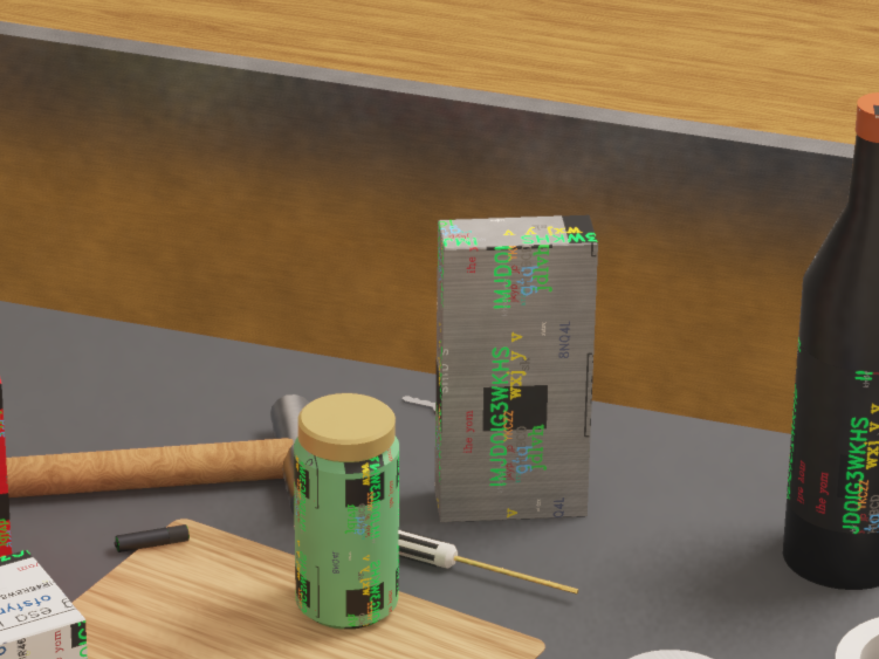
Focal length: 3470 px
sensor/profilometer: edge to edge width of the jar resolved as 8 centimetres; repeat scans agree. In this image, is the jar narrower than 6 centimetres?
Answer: no
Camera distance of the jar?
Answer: 267 centimetres
